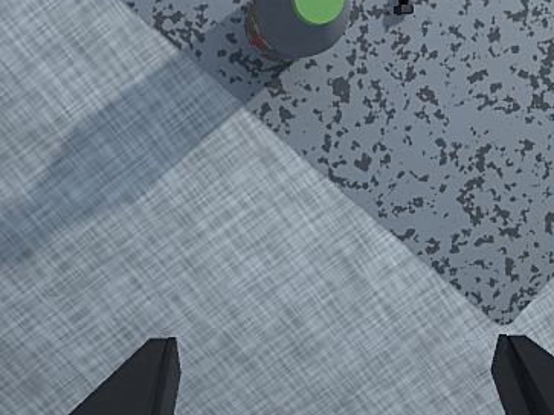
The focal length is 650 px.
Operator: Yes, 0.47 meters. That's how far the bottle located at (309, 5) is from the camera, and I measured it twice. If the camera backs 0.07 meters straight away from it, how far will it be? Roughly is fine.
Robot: 0.54 meters
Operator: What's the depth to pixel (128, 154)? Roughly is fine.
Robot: 0.7 meters
